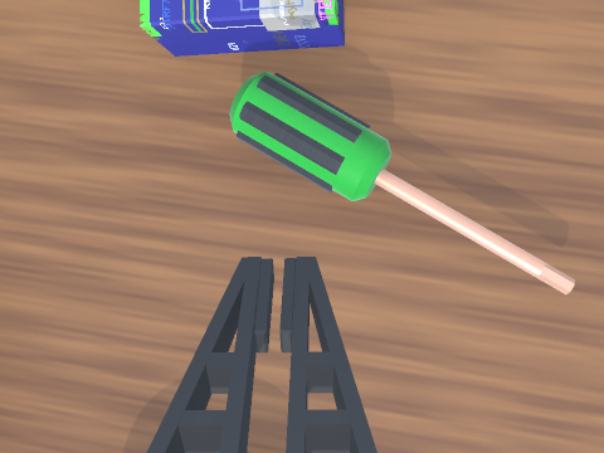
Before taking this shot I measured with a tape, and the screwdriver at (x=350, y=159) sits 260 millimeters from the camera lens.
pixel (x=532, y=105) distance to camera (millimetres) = 279
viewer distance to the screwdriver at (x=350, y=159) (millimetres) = 260
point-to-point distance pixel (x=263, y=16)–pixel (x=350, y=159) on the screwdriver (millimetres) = 65
